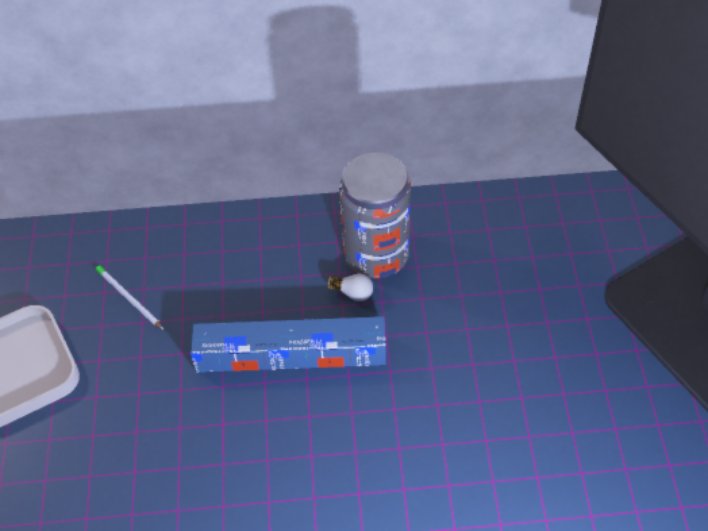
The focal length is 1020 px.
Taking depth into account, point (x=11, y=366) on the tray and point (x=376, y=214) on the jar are 463 mm apart.
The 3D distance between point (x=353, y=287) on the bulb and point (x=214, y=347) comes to 182 mm.
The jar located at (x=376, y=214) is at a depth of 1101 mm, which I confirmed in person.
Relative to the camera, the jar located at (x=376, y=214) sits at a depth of 1101 mm.
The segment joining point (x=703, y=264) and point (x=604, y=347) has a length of 167 mm.
